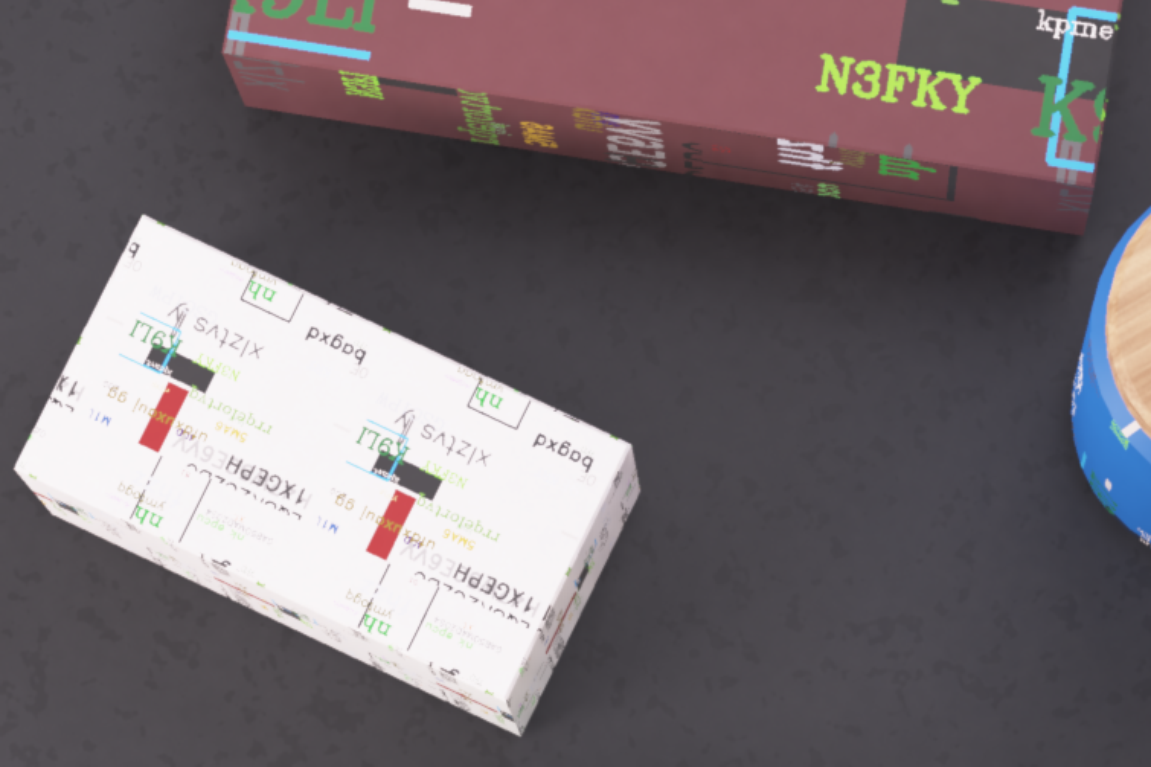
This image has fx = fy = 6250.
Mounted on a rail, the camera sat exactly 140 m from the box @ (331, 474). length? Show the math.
140 m can't be right, so I'll go by the picture.
Depth ≈ 143.0 cm
Edges: (73, 351), (588, 596)
Span in pixels = √((588 - 73)² + (596 - 351)²) = 570 px
Real span = depth × span in pixels / focal length = 143.0 × 570 / 6250 = 13.0 cm
